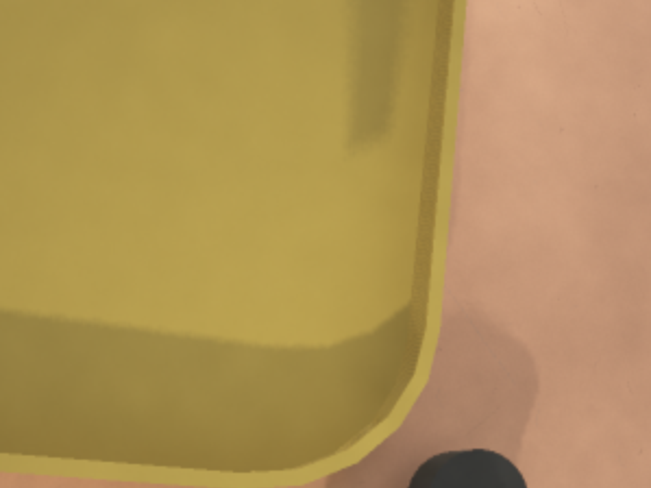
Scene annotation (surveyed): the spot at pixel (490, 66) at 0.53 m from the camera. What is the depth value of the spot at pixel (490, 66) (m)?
0.53 m.
